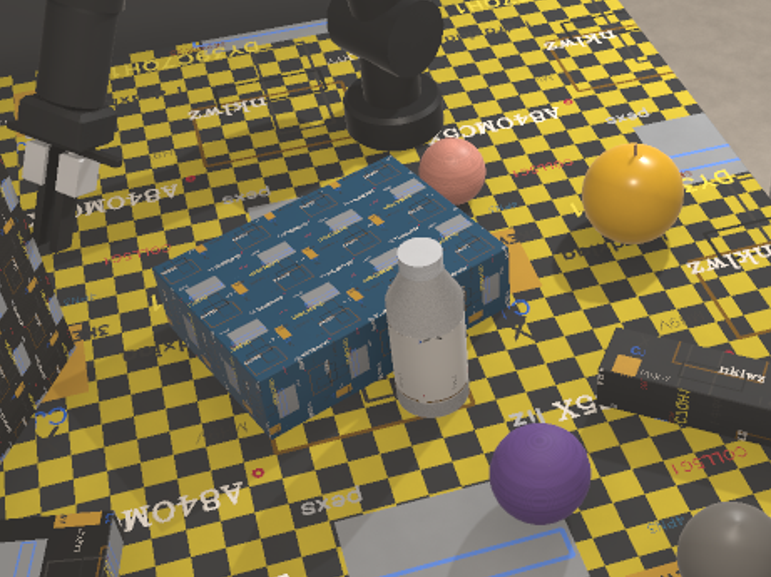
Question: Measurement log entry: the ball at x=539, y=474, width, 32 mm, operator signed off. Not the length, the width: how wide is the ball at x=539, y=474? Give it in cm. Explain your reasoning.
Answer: Real size = 3.2 cm (your figure)
Answer: 3.2 cm
